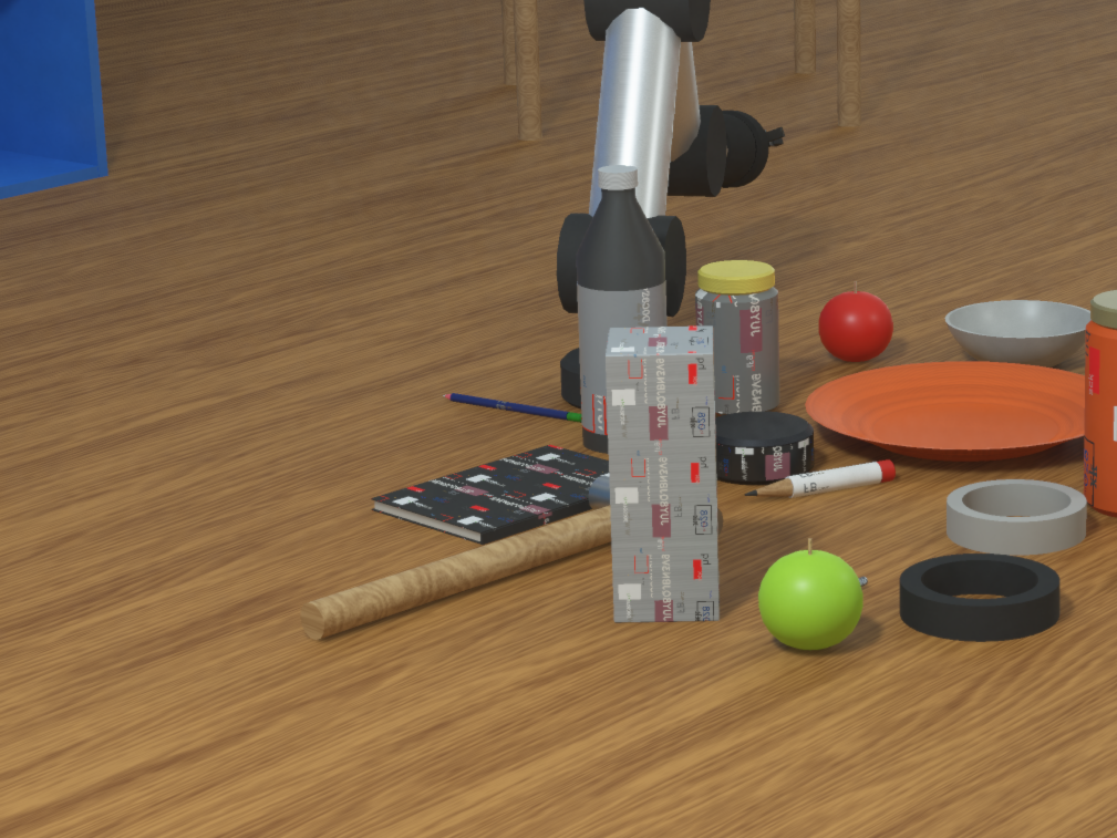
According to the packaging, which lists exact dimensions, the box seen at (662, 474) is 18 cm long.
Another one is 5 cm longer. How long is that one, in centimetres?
23 cm

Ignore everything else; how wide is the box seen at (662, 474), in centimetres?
Around 6 cm

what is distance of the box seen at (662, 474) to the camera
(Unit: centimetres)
Around 182 cm

